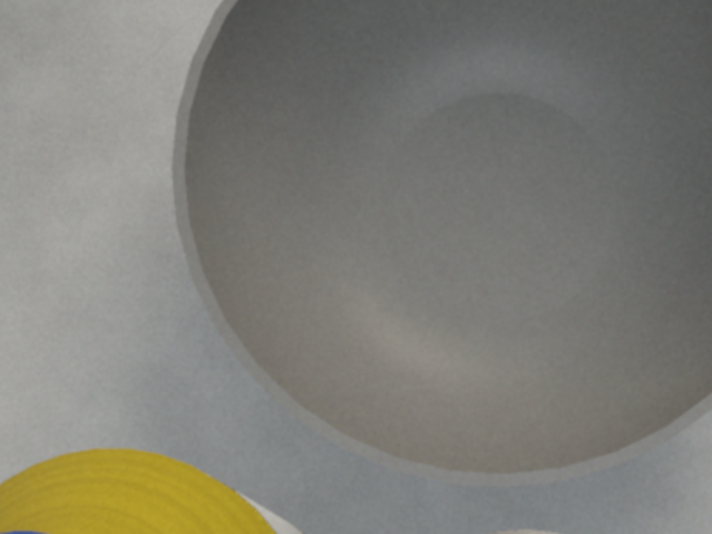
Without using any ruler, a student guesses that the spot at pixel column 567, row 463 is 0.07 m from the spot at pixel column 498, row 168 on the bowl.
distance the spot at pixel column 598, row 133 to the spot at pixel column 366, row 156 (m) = 0.06
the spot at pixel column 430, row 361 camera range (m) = 0.48
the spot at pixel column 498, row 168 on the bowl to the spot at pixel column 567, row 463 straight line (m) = 0.09
